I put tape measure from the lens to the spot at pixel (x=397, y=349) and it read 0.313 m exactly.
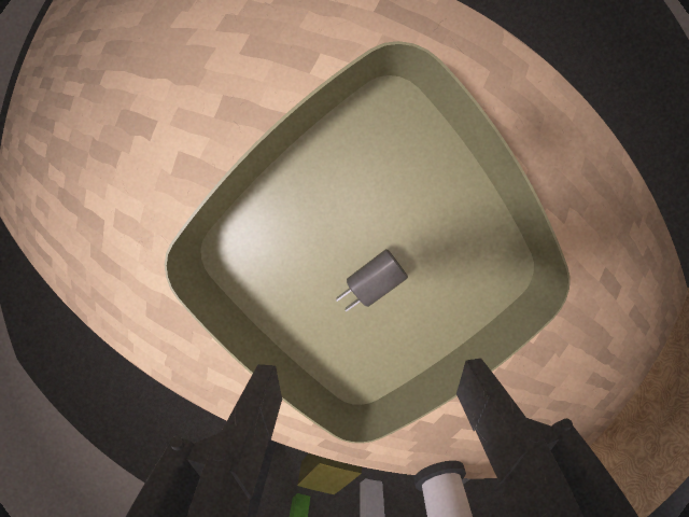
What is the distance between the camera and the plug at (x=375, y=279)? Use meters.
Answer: 0.262 m
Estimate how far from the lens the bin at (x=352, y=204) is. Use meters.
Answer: 0.269 m
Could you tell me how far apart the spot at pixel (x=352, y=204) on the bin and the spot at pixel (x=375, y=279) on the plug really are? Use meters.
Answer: 0.081 m
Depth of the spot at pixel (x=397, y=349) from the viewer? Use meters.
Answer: 0.313 m
